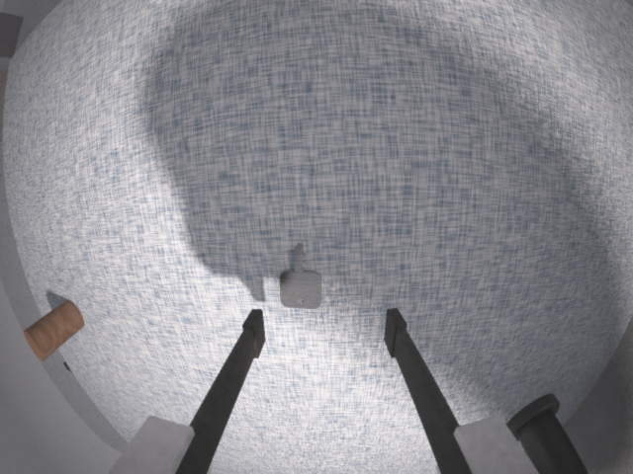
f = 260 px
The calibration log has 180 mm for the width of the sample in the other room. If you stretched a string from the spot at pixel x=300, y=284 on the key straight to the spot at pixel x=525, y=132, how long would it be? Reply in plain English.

A straight line from the spot at pixel x=300, y=284 on the key to the spot at pixel x=525, y=132 would be 186 mm long.

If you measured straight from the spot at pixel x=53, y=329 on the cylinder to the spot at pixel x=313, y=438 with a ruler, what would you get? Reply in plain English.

The segment joining the spot at pixel x=53, y=329 on the cylinder and the spot at pixel x=313, y=438 has a length of 318 mm.

